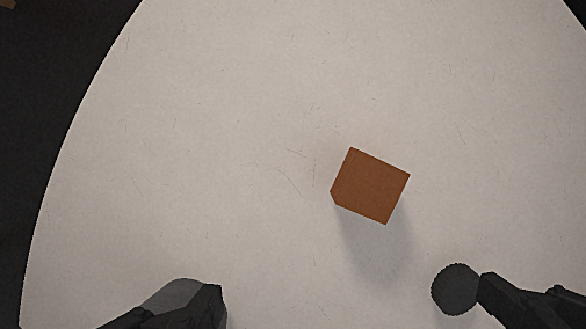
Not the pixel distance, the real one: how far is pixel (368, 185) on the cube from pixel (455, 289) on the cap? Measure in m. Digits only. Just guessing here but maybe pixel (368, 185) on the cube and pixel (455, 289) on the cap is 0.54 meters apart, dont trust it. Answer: 0.13
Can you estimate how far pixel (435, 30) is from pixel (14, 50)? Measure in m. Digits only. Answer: 1.95
